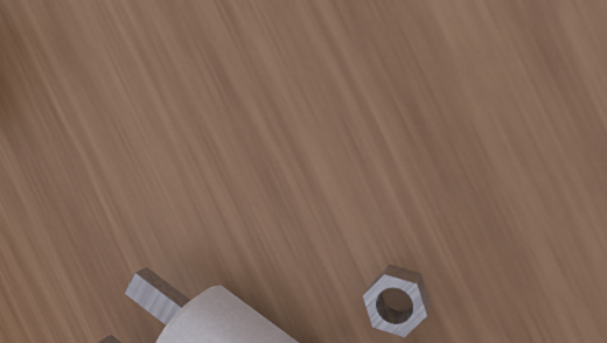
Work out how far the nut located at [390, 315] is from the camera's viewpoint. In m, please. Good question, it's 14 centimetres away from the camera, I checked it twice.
0.14
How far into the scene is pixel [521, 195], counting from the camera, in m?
0.125
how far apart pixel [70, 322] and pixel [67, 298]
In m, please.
0.009
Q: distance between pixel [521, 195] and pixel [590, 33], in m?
0.047
